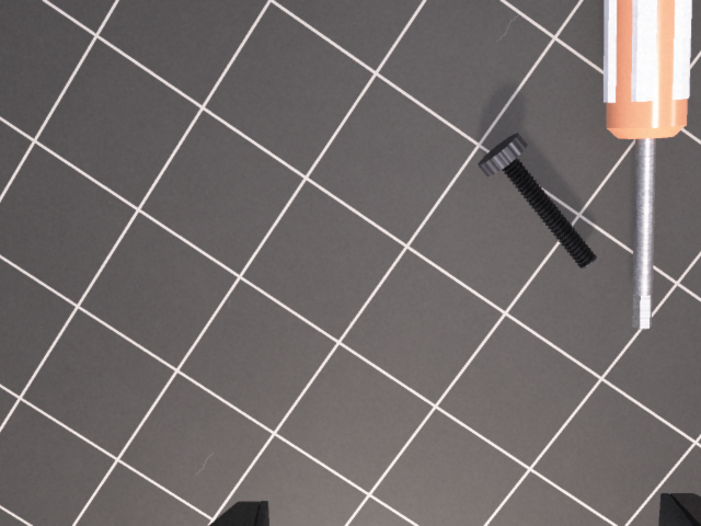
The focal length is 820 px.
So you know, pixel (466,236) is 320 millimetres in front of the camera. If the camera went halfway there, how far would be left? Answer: 160 millimetres
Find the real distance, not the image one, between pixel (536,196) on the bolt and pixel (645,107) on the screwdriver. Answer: About 48 millimetres
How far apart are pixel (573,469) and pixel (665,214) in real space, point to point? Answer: About 109 millimetres
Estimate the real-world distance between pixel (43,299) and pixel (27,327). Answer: About 14 millimetres
